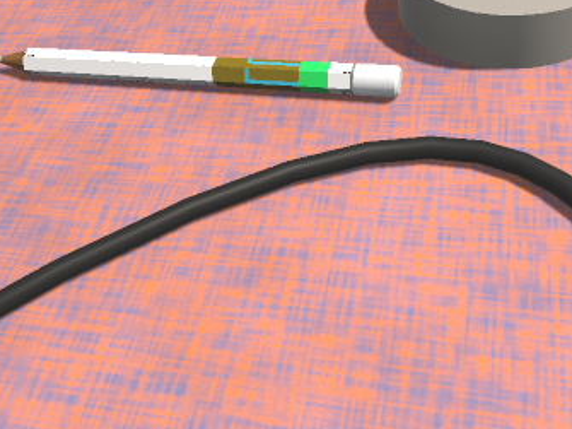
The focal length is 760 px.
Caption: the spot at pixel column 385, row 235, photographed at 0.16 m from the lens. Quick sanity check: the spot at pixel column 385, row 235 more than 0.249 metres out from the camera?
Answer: no
